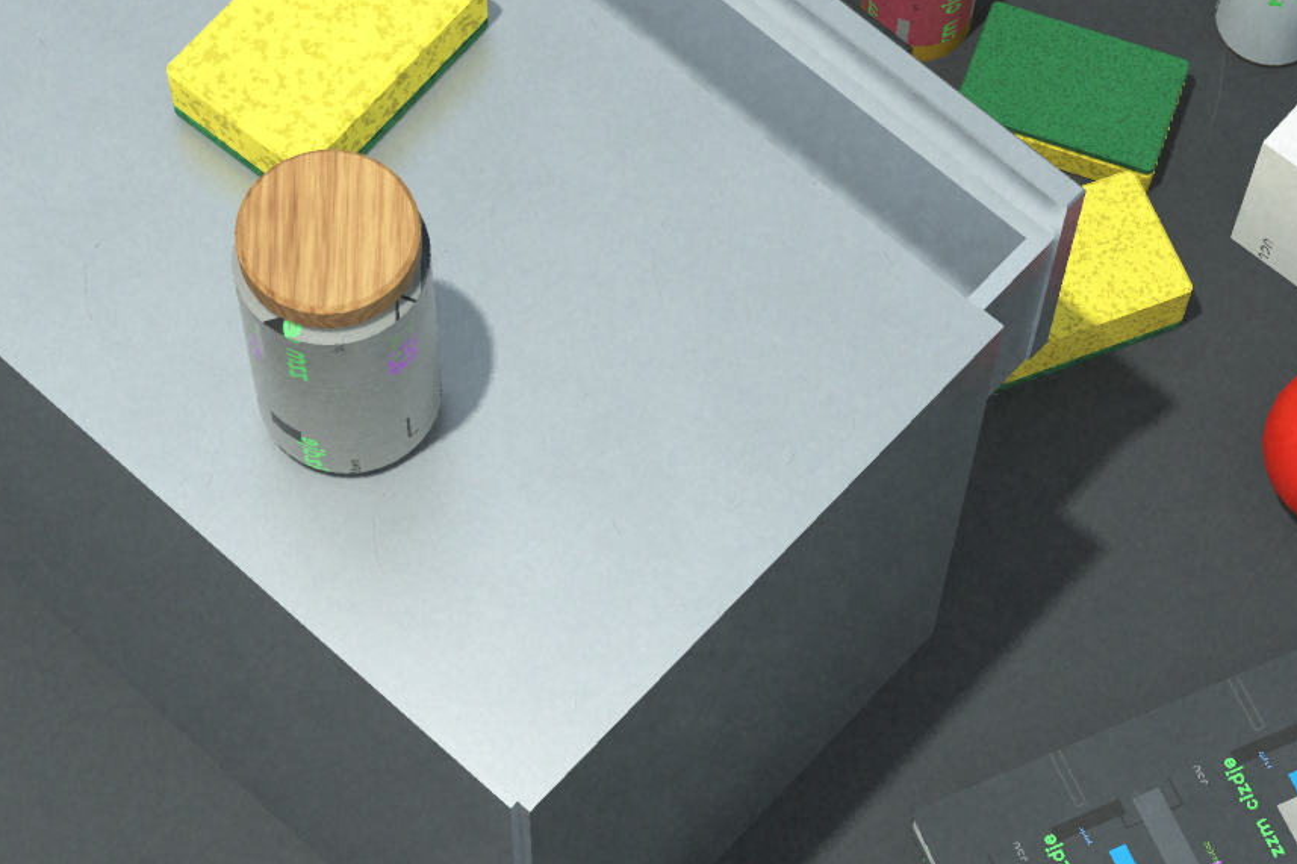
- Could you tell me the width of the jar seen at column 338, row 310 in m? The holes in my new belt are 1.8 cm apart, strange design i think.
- 0.07 meters
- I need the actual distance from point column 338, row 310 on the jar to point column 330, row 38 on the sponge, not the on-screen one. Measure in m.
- 0.19 meters
